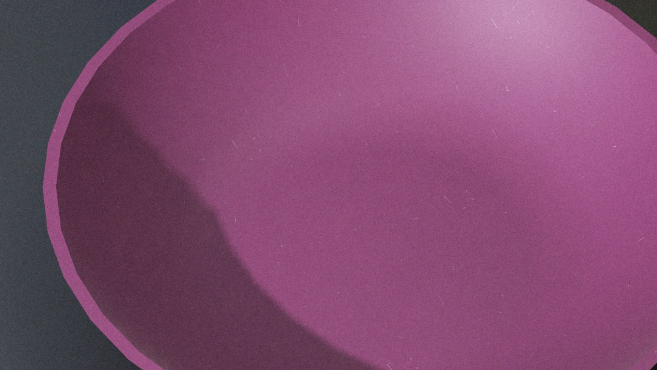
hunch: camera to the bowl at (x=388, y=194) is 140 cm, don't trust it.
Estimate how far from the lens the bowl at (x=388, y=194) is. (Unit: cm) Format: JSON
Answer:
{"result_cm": 59.2}
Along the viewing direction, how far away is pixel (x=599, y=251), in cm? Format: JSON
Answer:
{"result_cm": 57.5}
